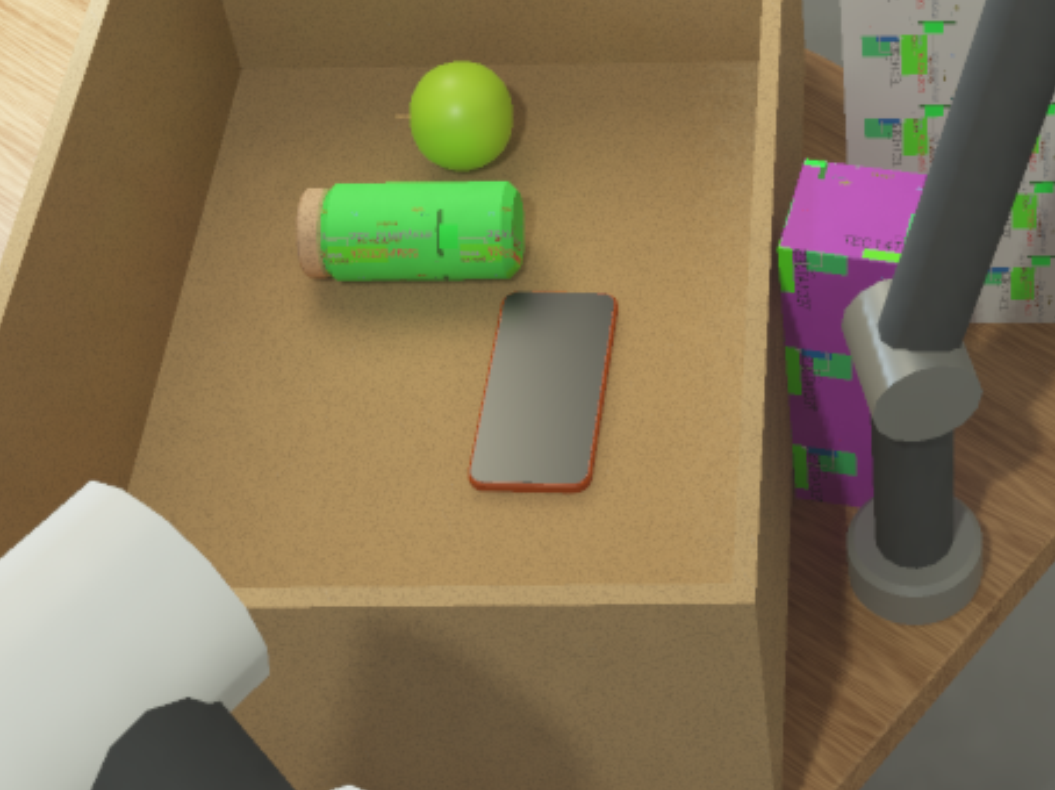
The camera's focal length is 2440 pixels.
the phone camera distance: 1.46m.
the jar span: 0.14m.
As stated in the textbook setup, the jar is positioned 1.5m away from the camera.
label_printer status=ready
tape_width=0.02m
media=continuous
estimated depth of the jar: 1.5m.
